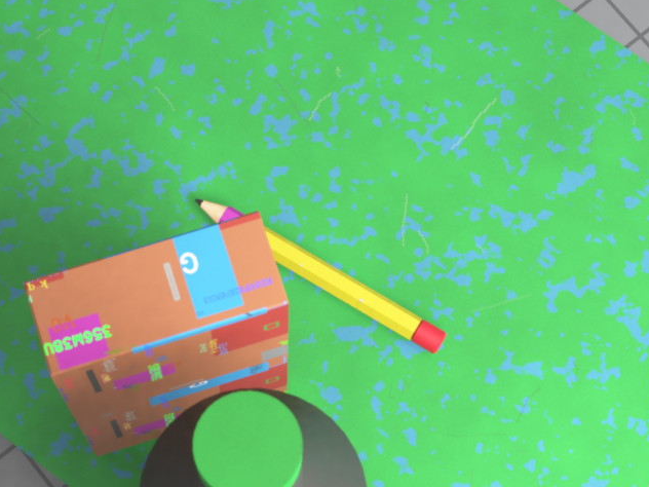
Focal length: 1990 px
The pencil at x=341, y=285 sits 33.6 inches from the camera.
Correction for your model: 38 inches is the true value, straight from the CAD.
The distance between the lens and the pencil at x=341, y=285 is 38 inches.
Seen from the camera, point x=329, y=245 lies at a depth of 38.7 inches.
